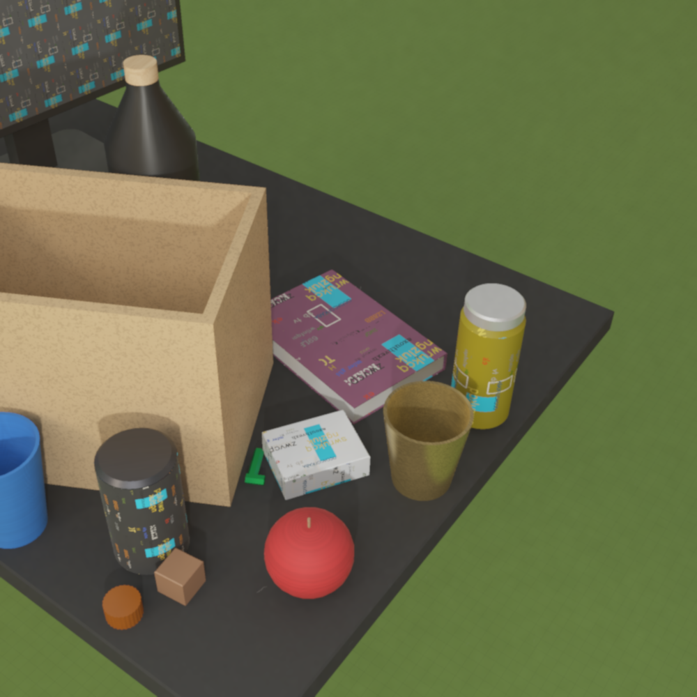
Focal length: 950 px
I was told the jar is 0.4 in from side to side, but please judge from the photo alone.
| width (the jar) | 2.4 in. |
